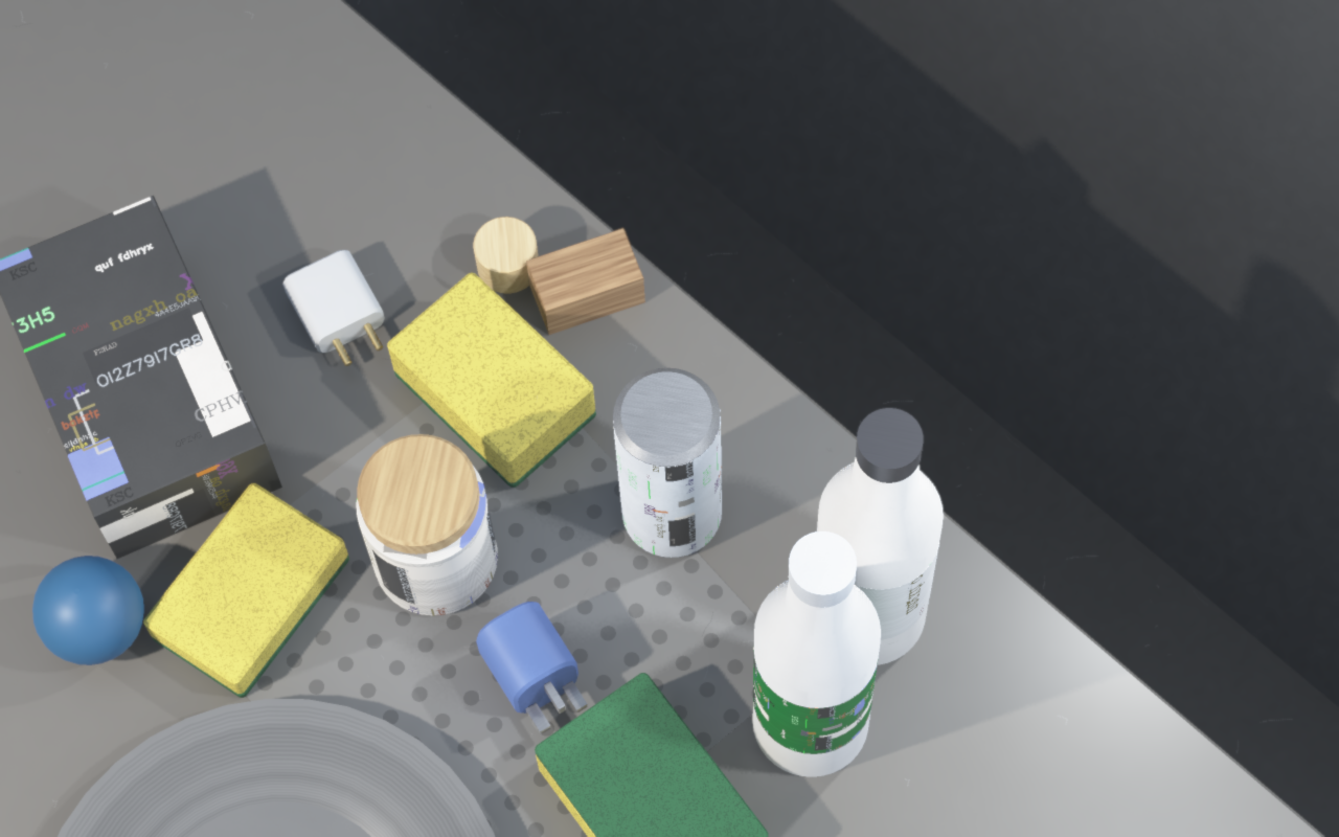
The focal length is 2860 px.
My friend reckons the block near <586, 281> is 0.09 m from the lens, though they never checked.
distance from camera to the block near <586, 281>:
1.55 m
